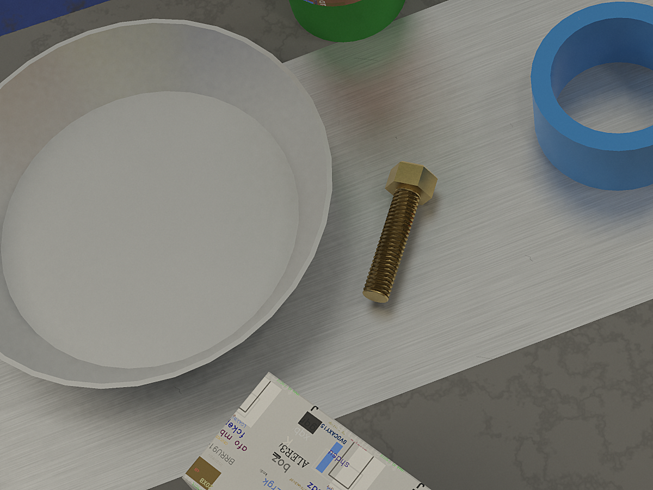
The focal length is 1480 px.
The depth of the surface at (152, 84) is 37 inches.
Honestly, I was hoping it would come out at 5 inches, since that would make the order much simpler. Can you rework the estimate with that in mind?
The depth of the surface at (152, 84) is 37 inches.
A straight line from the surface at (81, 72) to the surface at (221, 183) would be 5 inches long.
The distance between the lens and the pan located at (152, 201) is 35 inches.
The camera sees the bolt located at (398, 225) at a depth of 33 inches.
